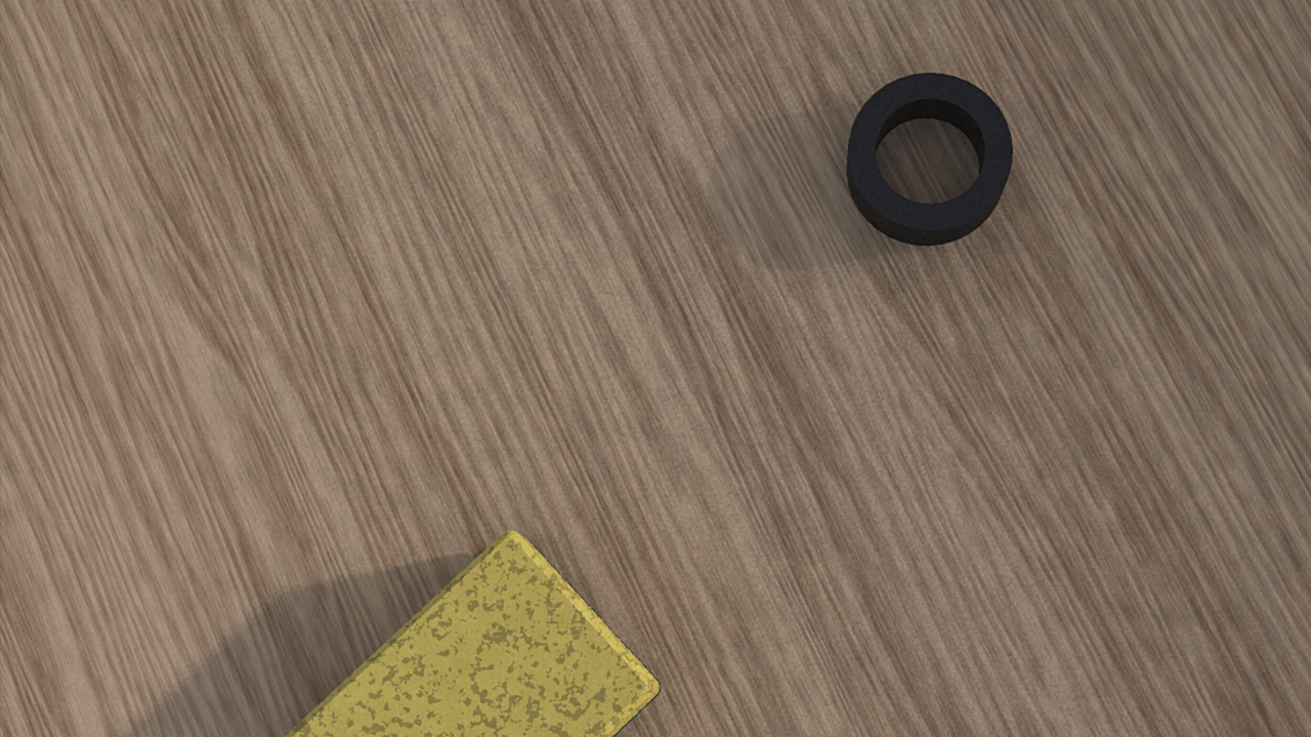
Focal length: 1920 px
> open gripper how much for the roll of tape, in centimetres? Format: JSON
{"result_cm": 4.8}
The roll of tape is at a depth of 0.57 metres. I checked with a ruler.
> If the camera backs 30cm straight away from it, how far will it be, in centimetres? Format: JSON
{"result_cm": 87}
